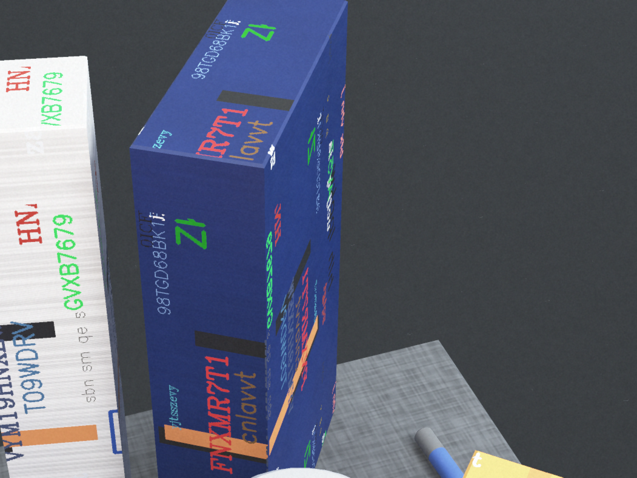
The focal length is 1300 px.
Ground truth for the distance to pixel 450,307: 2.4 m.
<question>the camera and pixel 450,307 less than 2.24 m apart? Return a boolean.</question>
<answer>False</answer>
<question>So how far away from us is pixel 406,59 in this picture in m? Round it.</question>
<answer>It's 3.13 m away.</answer>
